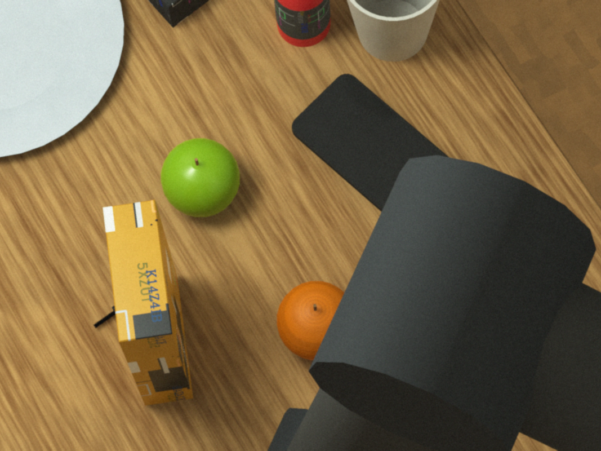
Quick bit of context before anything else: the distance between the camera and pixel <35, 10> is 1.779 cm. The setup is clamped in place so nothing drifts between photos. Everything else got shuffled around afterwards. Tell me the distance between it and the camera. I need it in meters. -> It looks closer to 1.779 m, so I'd double-check that 1.779 cm.
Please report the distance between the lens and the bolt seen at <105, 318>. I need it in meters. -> Approximately 1.68 m.
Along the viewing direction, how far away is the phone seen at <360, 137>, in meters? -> Approximately 1.723 m.
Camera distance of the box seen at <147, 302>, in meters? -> Approximately 1.506 m.
